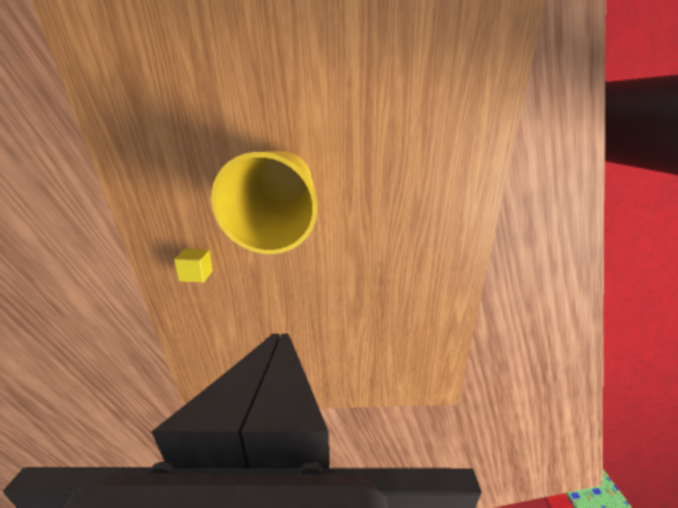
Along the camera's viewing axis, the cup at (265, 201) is 10.6 in out.
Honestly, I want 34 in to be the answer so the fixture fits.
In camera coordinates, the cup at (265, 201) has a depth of 10.6 in.
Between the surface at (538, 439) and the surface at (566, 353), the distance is 6.8 in.
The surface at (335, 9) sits 8.8 in from the camera.
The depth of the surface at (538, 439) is 17.9 in.
